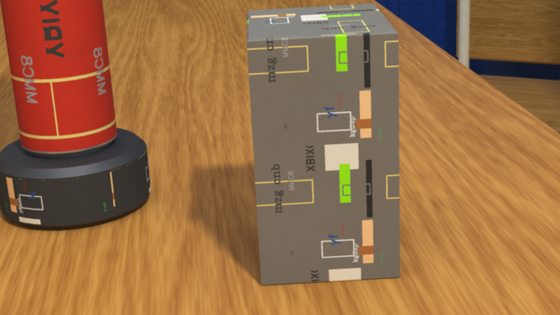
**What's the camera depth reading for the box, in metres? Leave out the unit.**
0.391

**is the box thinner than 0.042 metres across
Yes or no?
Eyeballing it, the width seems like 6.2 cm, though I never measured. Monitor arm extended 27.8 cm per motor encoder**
No.

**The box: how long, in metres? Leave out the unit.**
0.13

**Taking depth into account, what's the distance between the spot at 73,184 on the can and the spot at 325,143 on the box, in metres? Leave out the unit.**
0.154

